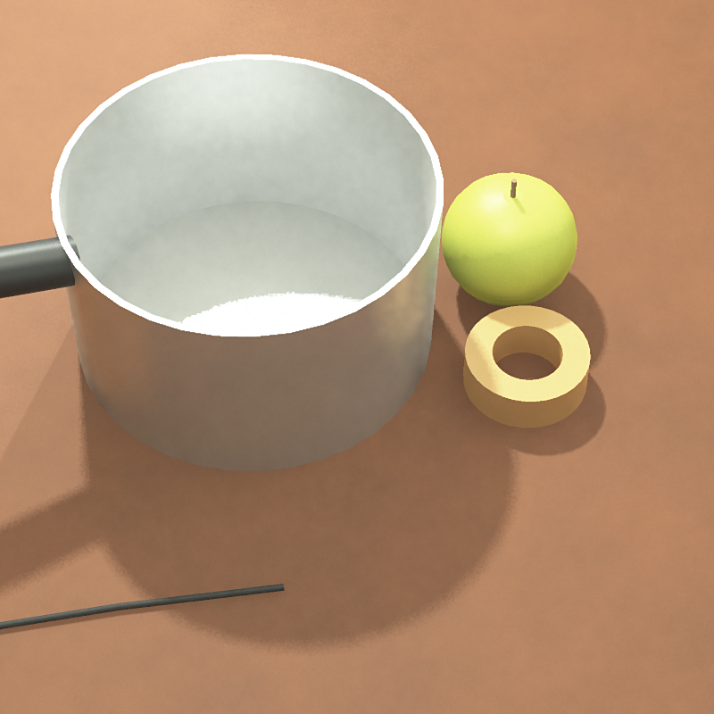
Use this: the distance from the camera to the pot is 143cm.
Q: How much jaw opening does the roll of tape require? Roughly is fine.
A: 8cm
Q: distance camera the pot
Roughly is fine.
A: 143cm
